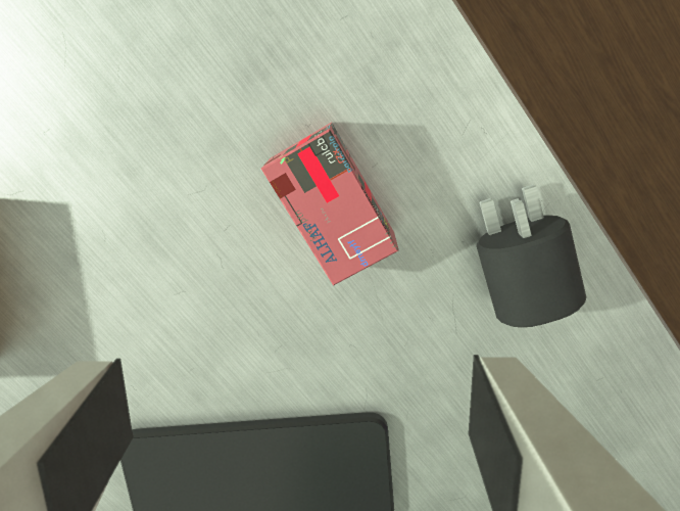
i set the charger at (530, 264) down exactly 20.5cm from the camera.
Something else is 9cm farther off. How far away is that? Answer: 29.5cm
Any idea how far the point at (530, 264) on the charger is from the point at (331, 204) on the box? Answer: About 7.4cm
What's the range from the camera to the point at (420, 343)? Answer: About 24.7cm
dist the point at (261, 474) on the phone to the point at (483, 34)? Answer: About 71.8cm
